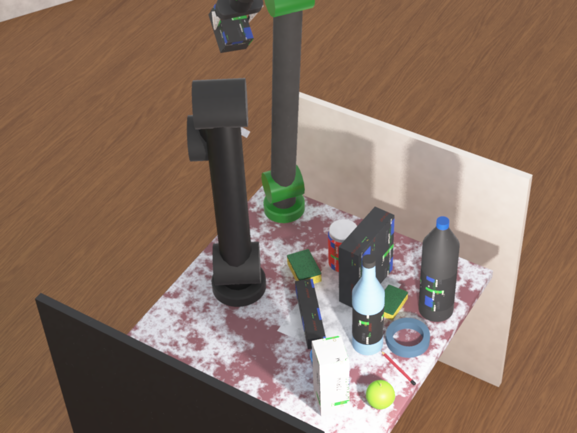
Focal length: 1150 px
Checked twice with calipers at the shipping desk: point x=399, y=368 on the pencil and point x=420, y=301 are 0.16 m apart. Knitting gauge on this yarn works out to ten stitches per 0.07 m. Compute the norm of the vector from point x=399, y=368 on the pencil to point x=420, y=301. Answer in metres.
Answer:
0.16 metres
